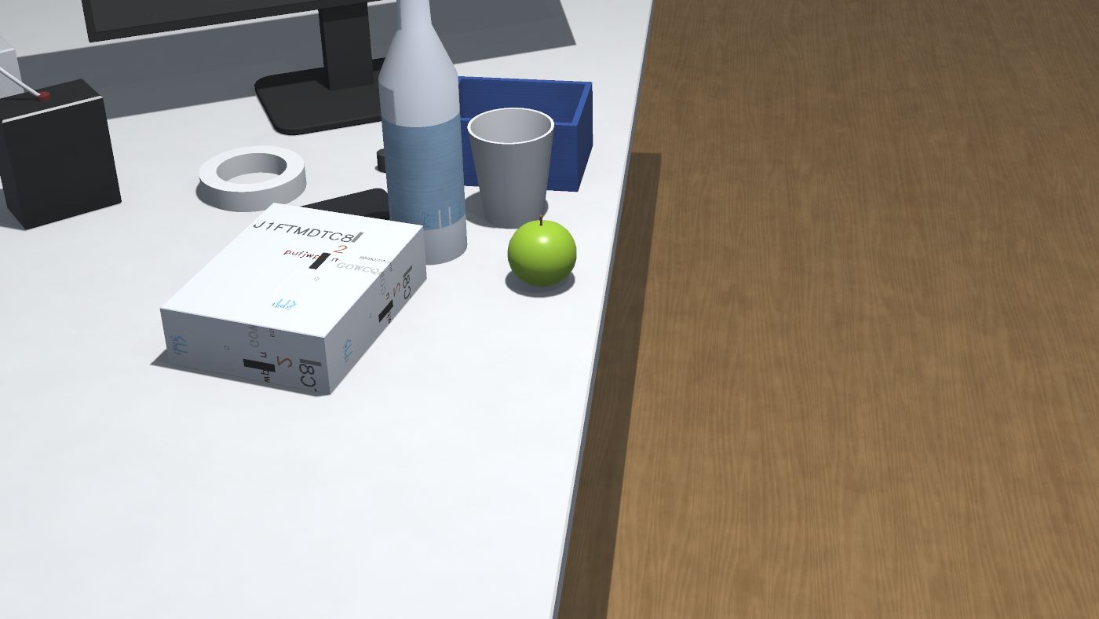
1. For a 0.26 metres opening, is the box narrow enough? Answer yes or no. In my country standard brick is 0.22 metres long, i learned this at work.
Yes
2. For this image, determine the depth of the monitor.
I'd estimate 1.93 metres.
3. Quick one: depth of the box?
About 1.42 metres.
